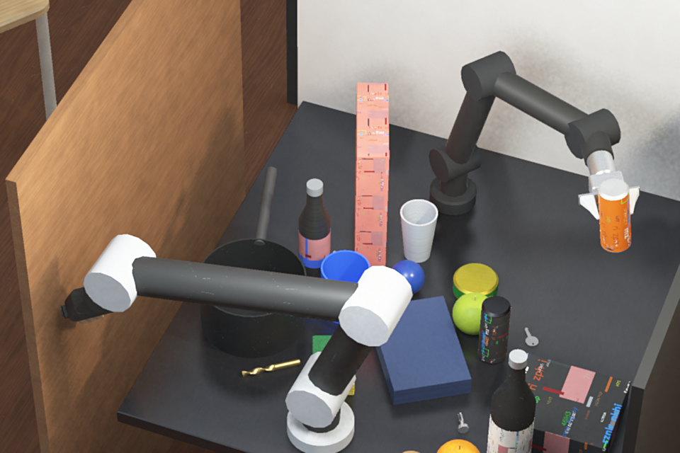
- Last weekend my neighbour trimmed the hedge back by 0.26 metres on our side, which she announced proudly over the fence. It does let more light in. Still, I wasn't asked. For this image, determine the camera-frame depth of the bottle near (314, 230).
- 4.26 metres
